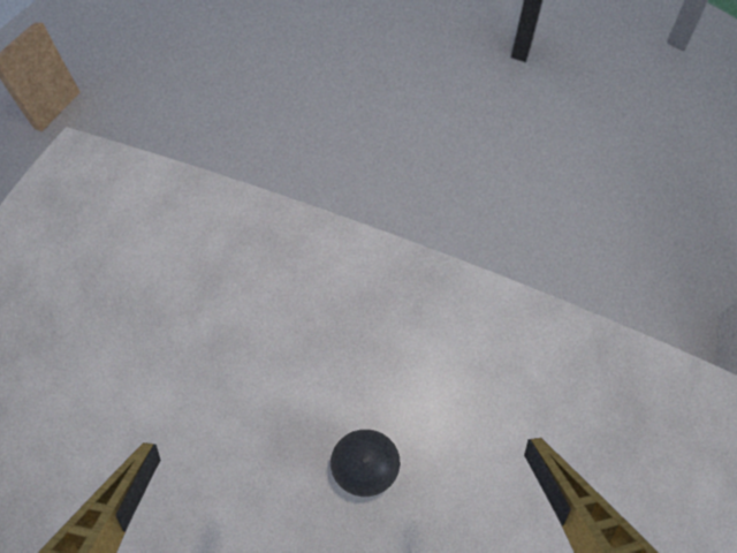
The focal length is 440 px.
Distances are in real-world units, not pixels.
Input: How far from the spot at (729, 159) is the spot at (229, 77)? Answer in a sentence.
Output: My estimate is 250.6 centimetres.
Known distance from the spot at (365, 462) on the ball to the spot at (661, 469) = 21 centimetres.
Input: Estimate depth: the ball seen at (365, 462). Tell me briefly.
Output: 21.2 centimetres.
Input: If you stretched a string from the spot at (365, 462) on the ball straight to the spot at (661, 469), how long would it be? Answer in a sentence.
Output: It comes to 21 centimetres.
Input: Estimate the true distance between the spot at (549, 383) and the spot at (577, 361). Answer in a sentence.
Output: It comes to 2.7 centimetres.
